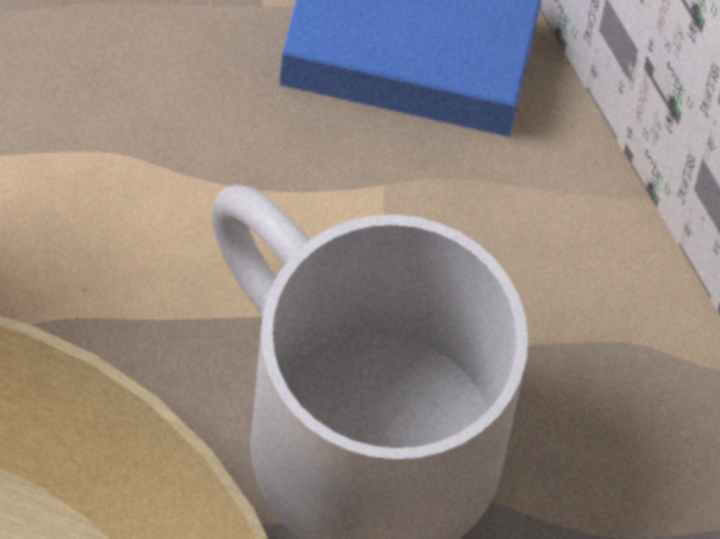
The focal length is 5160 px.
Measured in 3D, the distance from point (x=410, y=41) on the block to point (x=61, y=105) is 0.1m.
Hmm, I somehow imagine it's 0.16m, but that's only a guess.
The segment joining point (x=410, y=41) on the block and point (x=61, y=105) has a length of 0.1m.
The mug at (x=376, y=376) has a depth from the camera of 1.46m.
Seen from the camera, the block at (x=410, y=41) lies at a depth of 1.49m.
